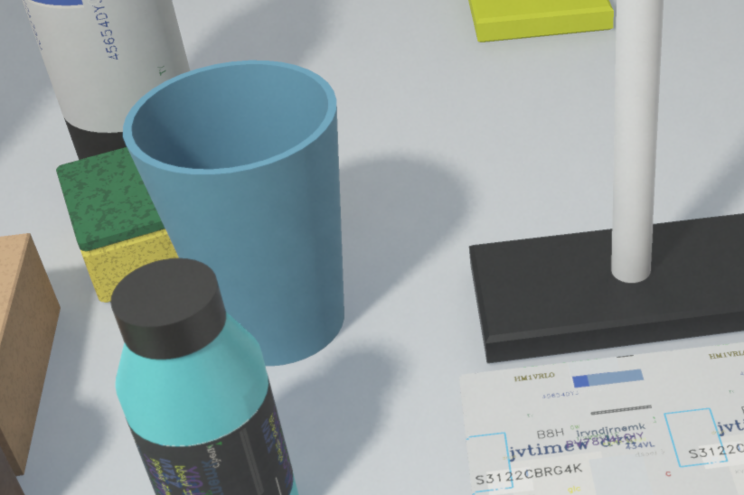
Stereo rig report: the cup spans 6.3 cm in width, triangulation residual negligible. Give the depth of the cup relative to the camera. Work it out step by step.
Real size = 6.3 cm (your figure)
Endpoints: (174, 248), (338, 172)
Size in pixels = sqrt((338 - 174)**2 + (248 - 172)**2) = 181 px
Focal length ~ 1130 px
Distance = focal length * real size / size in pixels = 1130 * 6.3 / 181 = 39.3 cm
